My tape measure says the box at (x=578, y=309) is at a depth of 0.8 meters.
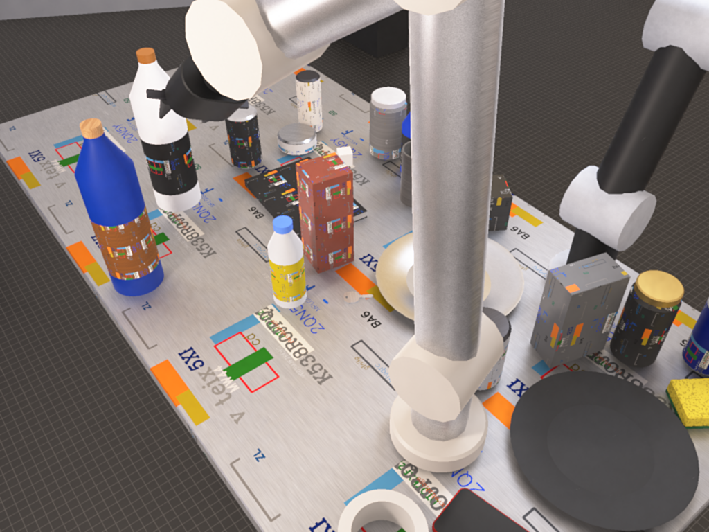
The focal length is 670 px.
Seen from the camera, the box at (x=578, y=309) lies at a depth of 0.8 meters.
